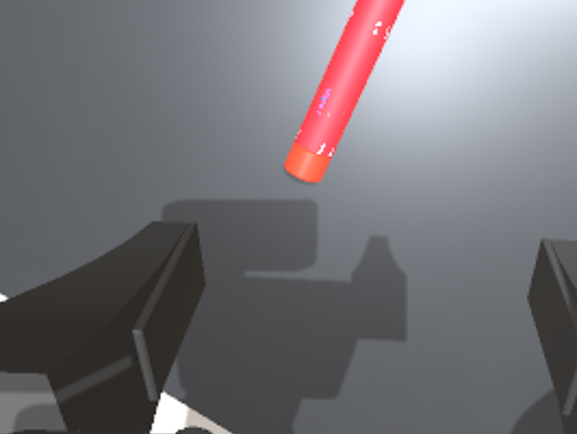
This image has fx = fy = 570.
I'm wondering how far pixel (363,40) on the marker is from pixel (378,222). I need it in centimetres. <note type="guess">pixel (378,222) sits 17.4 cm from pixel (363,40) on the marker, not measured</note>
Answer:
8.9
